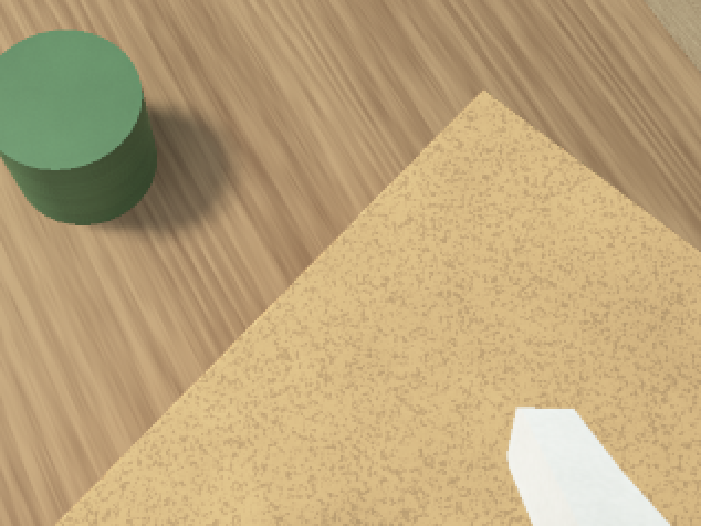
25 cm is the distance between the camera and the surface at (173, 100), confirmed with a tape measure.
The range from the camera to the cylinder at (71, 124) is 20 cm.
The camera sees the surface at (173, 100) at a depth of 25 cm.
